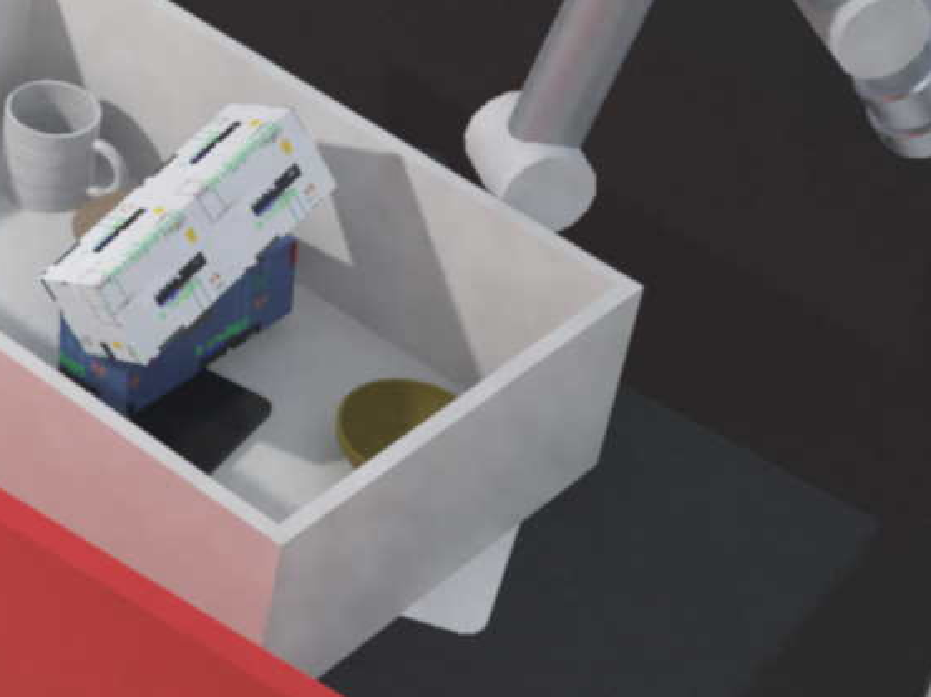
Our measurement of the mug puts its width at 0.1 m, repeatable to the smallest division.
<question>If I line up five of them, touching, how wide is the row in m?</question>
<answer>0.5 m</answer>
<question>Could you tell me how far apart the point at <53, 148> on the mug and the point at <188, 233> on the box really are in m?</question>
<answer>0.29 m</answer>
